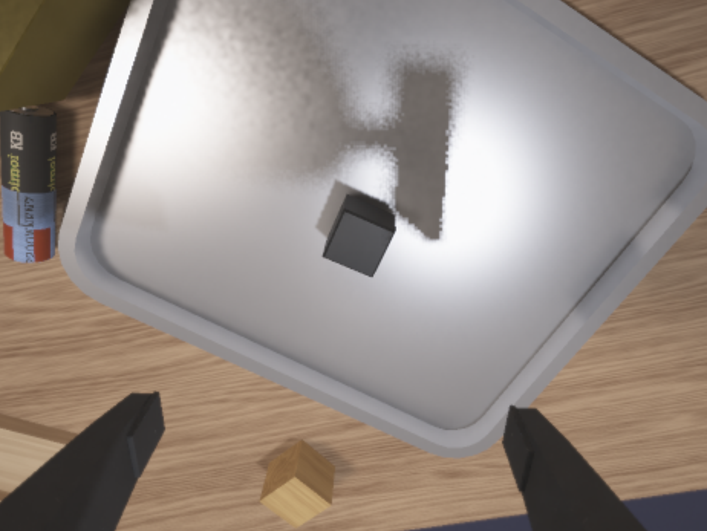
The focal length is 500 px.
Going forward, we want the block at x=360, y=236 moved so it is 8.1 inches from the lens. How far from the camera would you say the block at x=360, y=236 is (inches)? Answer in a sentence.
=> I'd estimate 8.6 inches.
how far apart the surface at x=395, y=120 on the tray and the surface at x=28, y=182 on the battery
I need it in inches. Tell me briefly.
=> Roughly 6.5 inches in a straight line.
